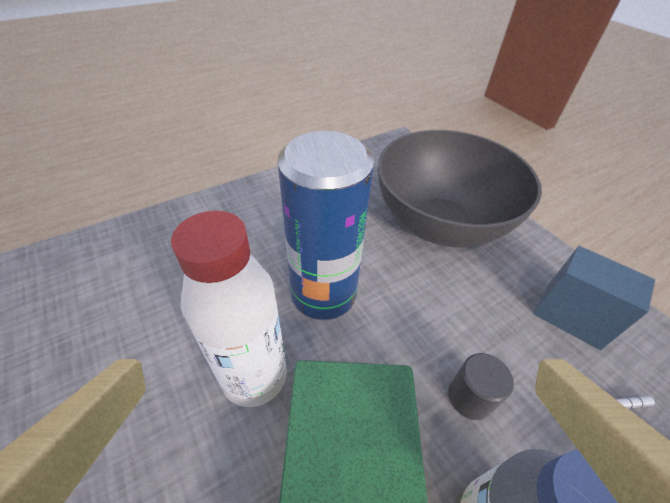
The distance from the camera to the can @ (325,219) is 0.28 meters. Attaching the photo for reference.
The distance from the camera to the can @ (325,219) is 0.28 meters.
